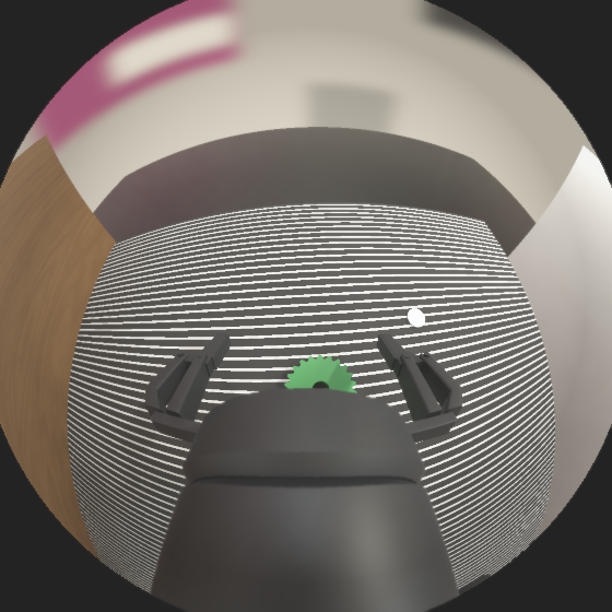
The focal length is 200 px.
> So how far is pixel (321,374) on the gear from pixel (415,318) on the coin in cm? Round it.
11 cm.
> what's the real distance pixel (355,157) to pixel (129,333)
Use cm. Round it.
290 cm.
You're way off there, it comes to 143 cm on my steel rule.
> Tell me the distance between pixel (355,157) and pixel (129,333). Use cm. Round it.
143 cm.
